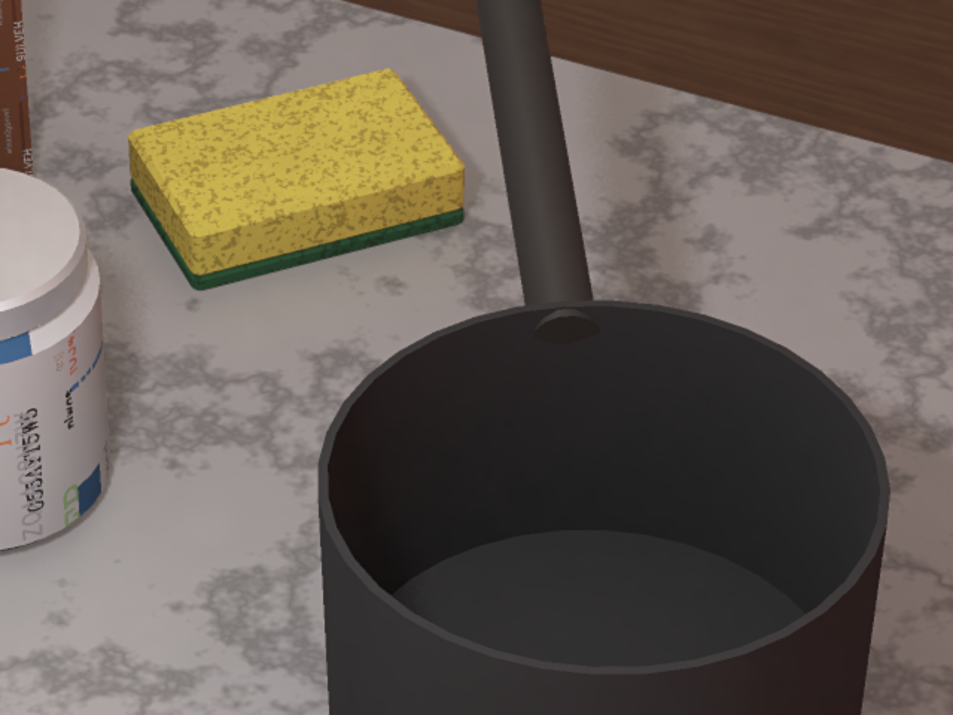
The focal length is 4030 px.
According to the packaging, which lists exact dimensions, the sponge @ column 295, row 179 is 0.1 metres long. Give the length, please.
It's 0.1 metres long.
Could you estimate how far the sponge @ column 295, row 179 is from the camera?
The depth is 1.3 metres.
